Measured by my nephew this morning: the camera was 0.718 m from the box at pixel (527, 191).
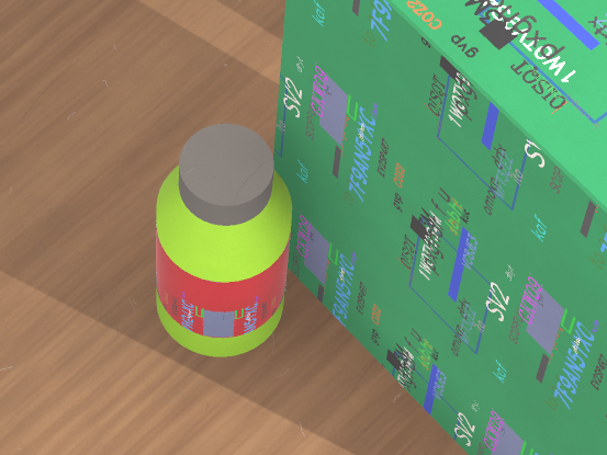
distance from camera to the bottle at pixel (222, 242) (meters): 0.822
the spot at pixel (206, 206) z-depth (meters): 0.809
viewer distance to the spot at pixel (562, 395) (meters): 0.781
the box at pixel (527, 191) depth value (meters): 0.718
